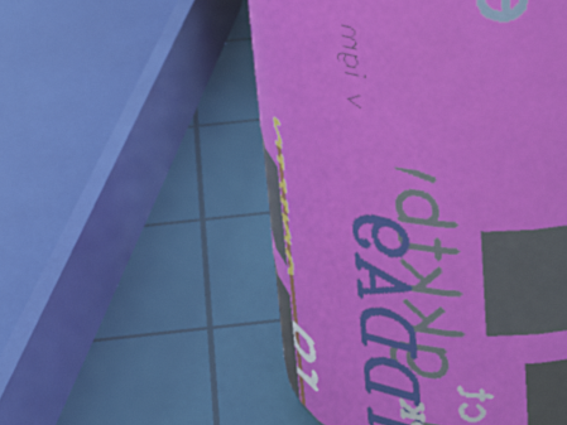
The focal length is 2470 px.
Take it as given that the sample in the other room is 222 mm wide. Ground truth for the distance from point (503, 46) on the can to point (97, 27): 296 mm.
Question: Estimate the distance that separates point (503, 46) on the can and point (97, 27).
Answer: 296 mm

